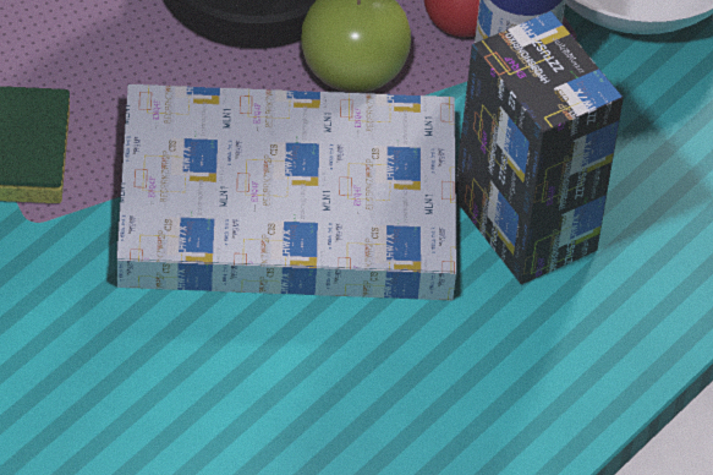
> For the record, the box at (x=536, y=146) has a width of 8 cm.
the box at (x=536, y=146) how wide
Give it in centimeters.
8 cm
